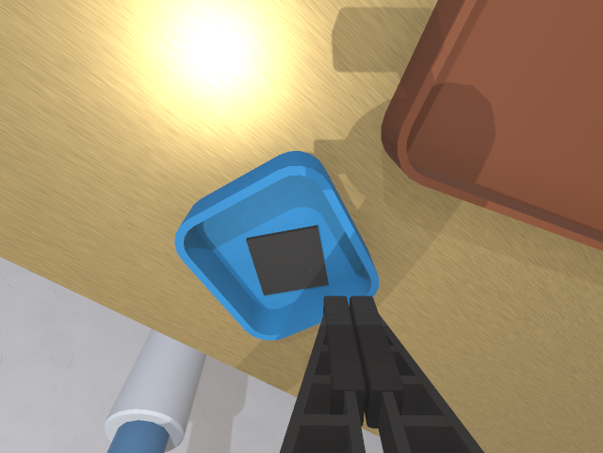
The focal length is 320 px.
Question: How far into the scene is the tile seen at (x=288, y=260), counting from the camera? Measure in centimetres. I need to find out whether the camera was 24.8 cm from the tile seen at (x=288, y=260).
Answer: ~27 centimeters

